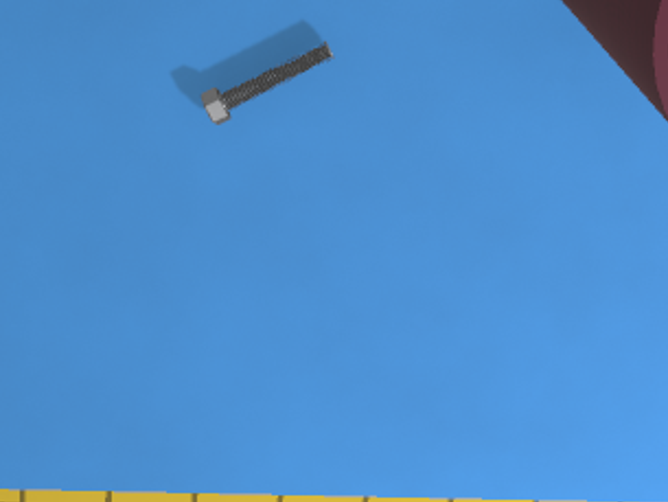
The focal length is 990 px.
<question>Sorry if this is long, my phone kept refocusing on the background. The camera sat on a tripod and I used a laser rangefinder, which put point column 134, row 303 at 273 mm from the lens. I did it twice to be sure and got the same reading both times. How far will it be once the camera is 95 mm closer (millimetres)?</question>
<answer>Going by the figure you gave, it's 178 mm.</answer>
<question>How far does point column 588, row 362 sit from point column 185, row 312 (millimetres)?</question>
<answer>It comes to 117 mm.</answer>
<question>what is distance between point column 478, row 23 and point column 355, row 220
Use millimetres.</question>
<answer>60 mm</answer>
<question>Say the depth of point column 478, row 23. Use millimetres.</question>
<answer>Depth: 249 mm.</answer>
